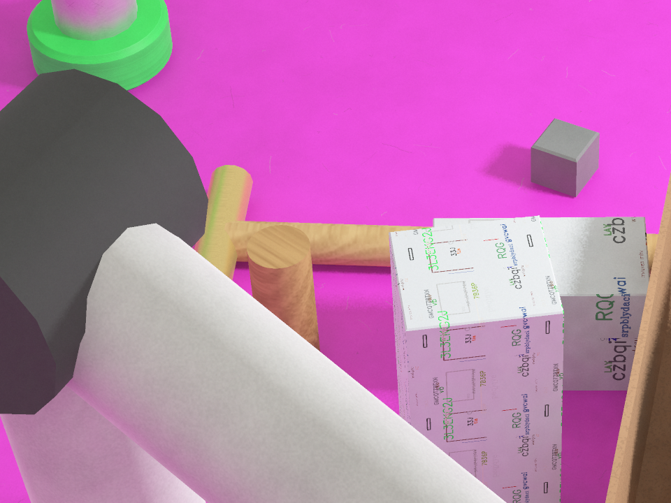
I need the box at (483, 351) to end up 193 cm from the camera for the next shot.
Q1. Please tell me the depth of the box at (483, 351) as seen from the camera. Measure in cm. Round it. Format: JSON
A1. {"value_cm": 98}

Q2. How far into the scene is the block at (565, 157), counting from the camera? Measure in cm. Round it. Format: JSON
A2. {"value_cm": 129}

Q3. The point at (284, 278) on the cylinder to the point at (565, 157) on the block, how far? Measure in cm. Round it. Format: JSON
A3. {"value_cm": 23}

